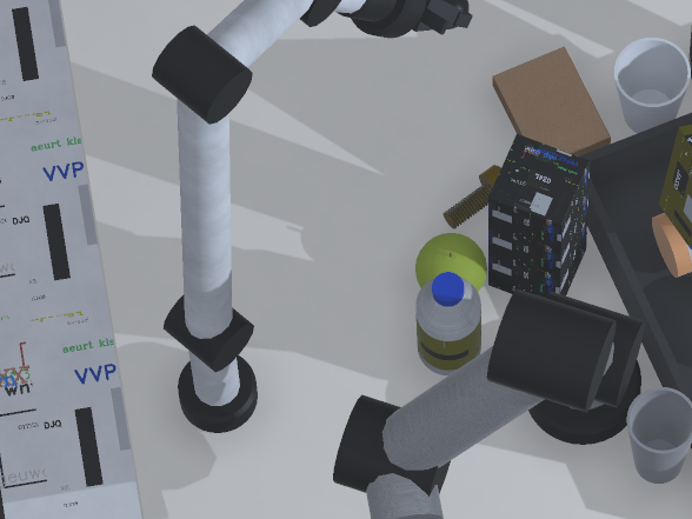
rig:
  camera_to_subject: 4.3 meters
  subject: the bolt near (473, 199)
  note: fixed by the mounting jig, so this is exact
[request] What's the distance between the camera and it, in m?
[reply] 4.3 m
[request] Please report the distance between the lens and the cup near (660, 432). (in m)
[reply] About 4.22 m
